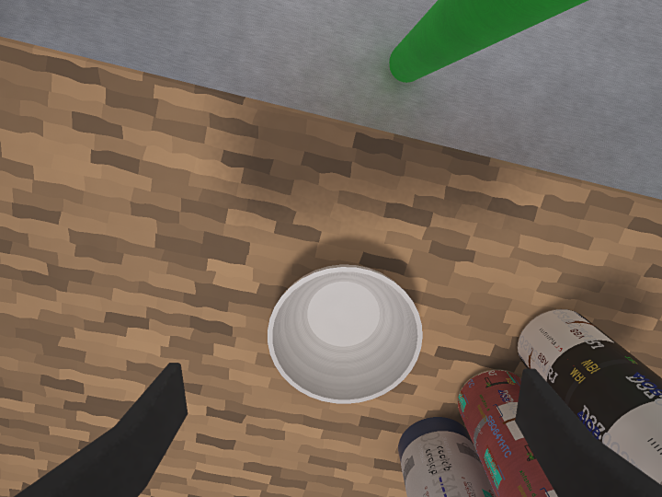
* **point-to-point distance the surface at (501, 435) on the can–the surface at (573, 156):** 39 inches
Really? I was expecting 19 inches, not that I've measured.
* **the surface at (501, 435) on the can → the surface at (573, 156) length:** 39 inches
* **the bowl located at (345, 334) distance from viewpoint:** 11 inches
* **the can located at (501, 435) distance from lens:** 10 inches
